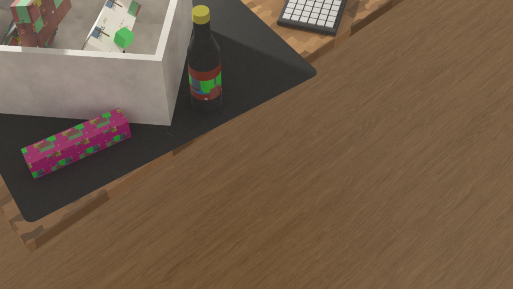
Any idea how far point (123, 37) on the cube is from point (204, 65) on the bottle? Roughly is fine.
About 0.17 m.
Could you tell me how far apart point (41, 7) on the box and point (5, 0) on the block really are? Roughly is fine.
Somewhere around 0.14 m.
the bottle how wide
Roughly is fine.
Just about 0.06 m.
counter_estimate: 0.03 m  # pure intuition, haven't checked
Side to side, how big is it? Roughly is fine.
Maybe 0.06 m.
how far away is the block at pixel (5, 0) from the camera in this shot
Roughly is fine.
Maybe 1.25 m.
